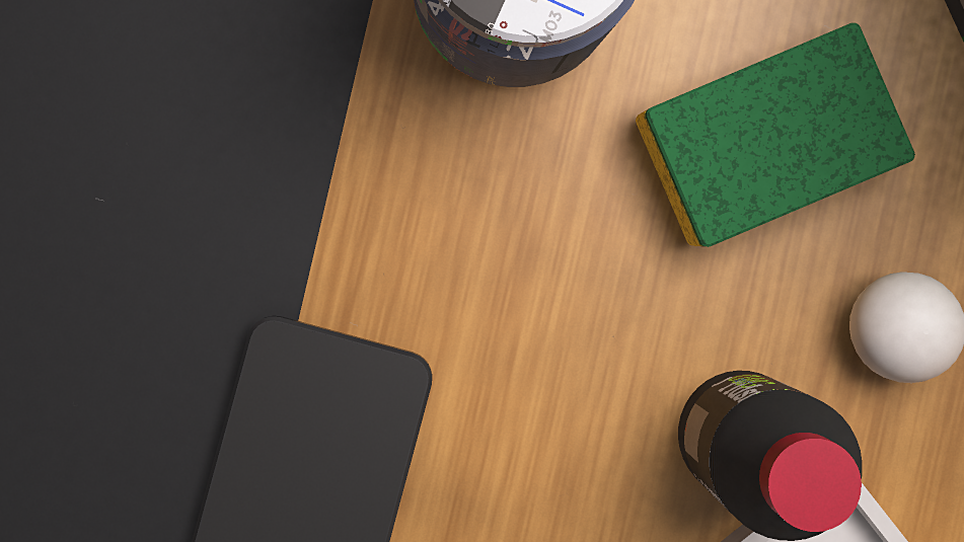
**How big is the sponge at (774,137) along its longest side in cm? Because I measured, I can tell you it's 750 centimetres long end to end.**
It looks closer to 9.2 centimetres, so I'd double-check that 750 centimetres.

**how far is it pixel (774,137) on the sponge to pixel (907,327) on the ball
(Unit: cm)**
About 8.6 centimetres

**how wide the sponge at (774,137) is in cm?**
About 5.7 centimetres

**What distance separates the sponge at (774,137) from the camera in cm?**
About 52.6 centimetres

